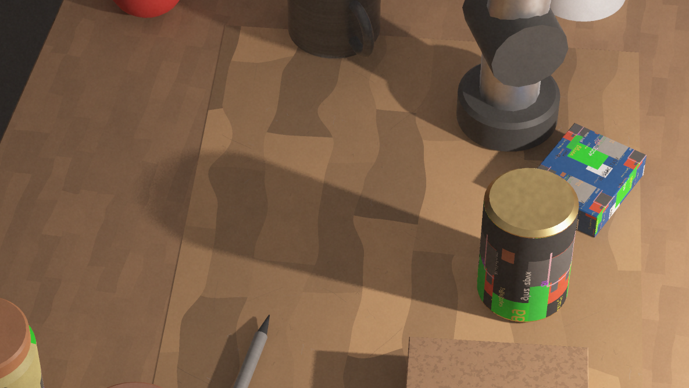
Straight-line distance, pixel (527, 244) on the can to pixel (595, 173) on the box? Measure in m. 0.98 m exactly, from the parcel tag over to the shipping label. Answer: About 0.18 m.
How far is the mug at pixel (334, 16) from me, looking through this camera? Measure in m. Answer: About 1.77 m.
